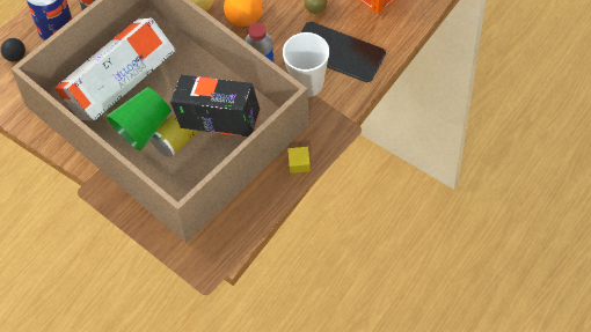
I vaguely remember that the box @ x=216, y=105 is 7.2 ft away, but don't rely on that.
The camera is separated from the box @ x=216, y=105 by 6.8 ft.
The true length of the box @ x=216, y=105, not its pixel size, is 0.5 ft.
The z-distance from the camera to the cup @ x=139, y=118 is 6.9 ft.
